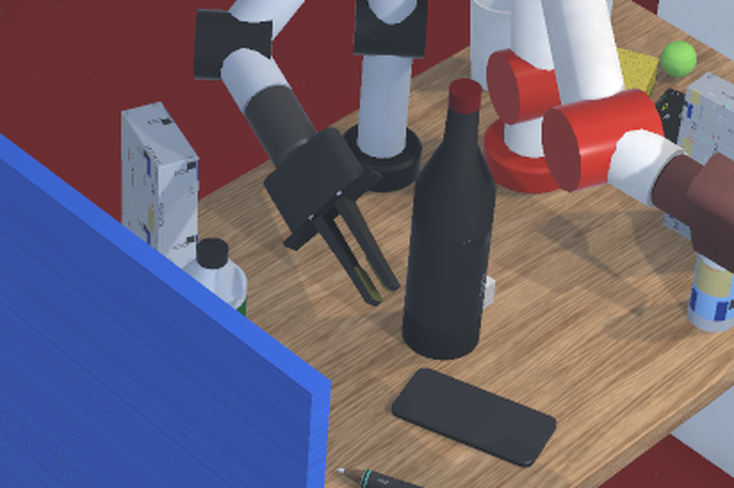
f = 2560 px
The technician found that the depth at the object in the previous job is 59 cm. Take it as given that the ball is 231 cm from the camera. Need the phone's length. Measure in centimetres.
12 cm.
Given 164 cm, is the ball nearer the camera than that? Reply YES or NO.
NO
